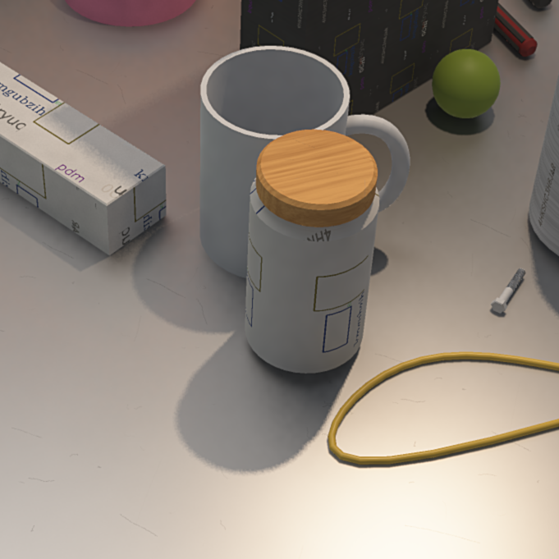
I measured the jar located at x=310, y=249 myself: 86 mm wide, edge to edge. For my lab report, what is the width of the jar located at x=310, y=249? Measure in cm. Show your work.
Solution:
True size ≈ 8.6 cm (from the question)
No estimate is needed, so the answer is 8.6 cm.
